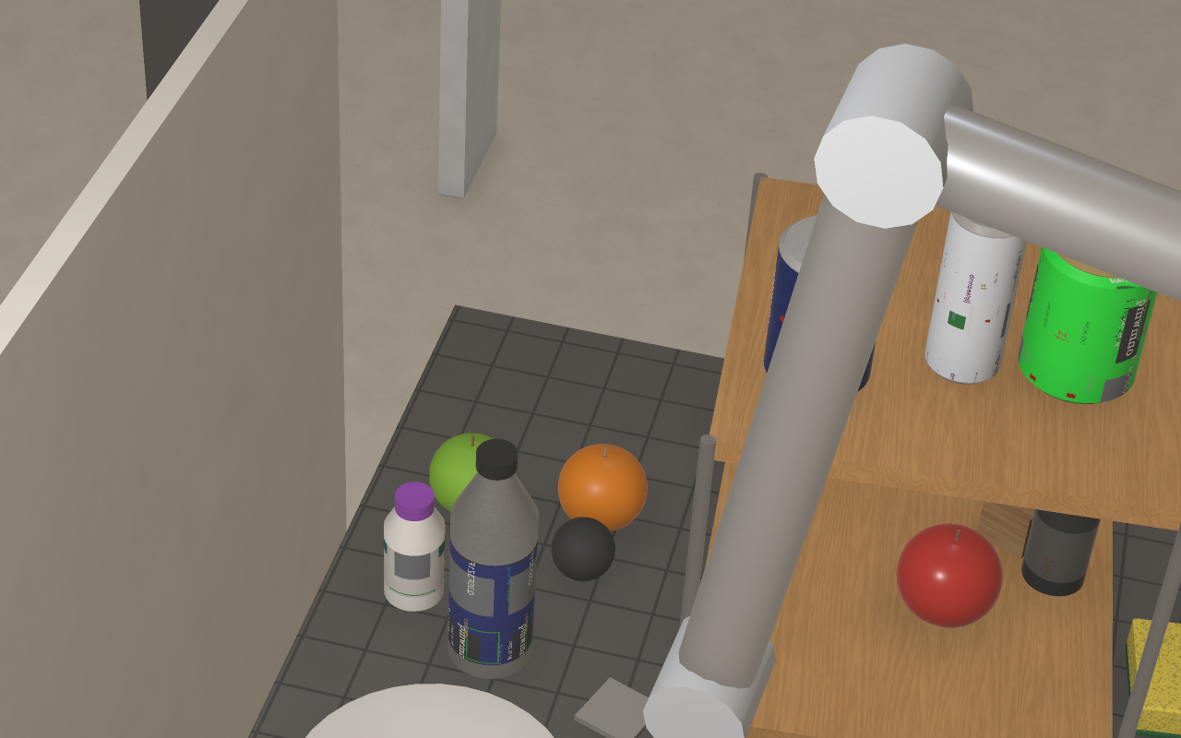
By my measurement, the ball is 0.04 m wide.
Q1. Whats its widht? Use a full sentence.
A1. The ball has a width of 0.04 m.

